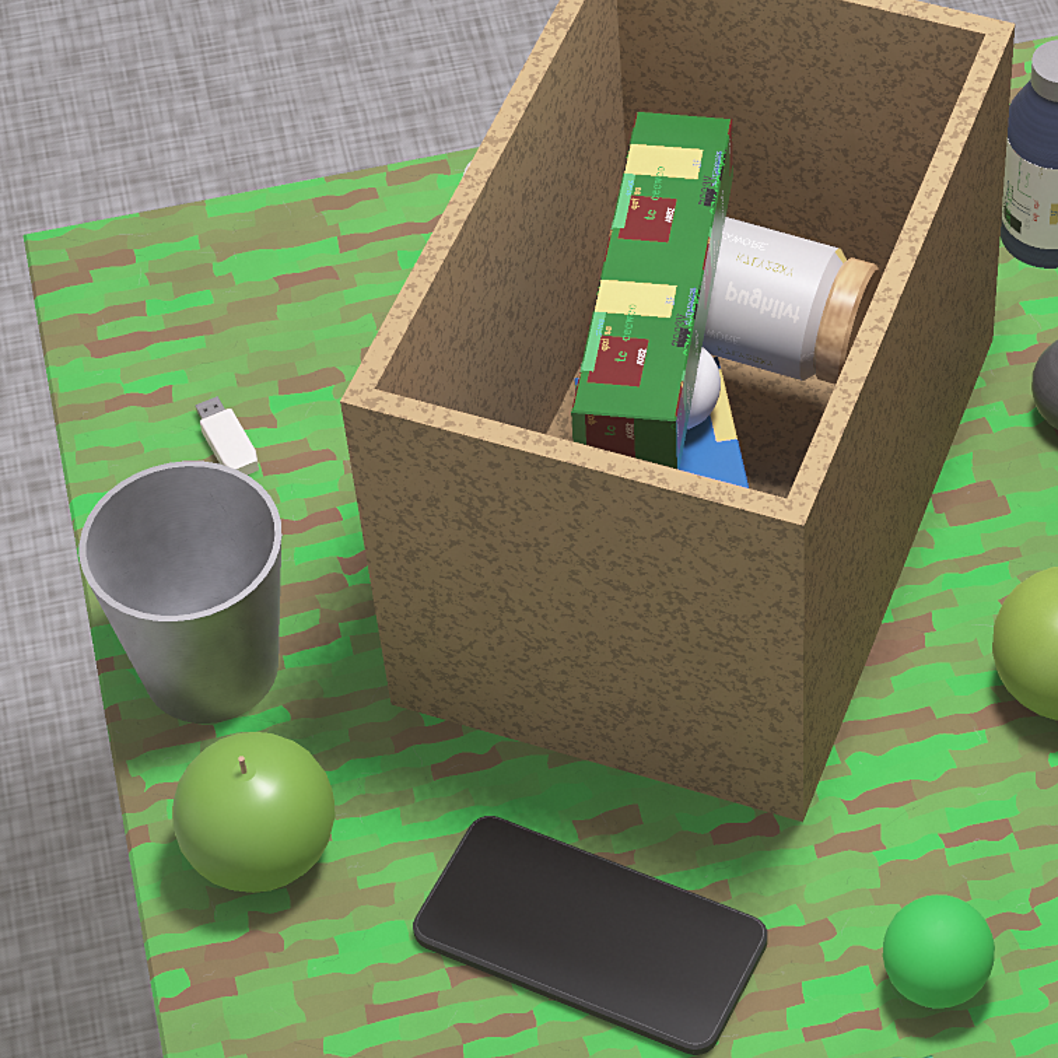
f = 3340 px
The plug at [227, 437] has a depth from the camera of 1.62 metres.
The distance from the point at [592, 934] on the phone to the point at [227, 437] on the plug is 0.33 metres.
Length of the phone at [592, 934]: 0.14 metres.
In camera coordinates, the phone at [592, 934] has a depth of 1.4 metres.
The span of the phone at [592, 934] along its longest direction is 0.14 metres.
